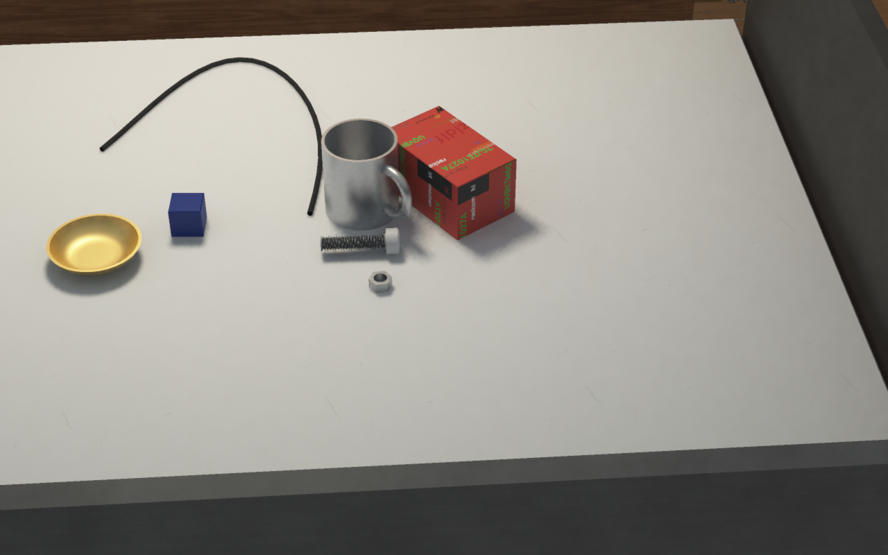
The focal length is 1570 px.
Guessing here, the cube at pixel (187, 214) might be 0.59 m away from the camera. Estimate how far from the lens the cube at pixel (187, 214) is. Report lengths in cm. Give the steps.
Actual size ≈ 3.6 cm
Endpoints: (168, 215), (206, 215)
Size in the image = 206 - 168 = 38 px
Distance from the camera = focal length * actual size / size in the image = 1570 * 3.6 / 38 = 148.7 cm
